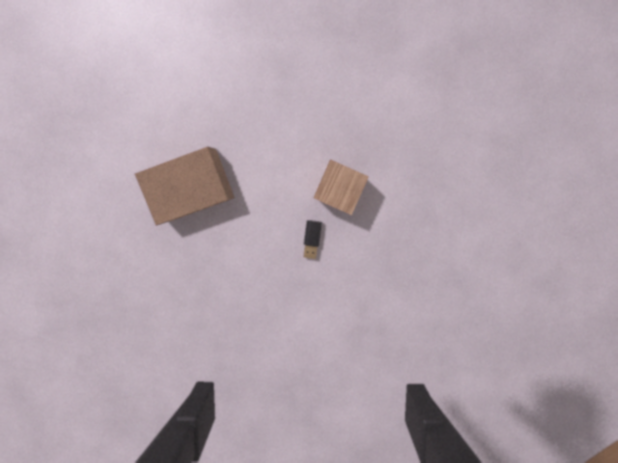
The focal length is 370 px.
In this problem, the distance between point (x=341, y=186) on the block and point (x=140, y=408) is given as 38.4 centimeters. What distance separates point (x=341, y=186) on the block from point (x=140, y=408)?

38.4 centimeters

